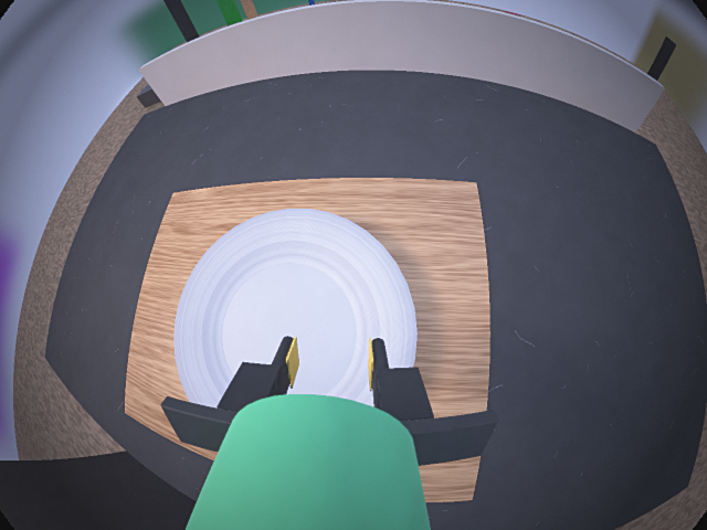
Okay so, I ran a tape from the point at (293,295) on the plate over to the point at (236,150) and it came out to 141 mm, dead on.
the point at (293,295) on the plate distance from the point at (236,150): 141 mm
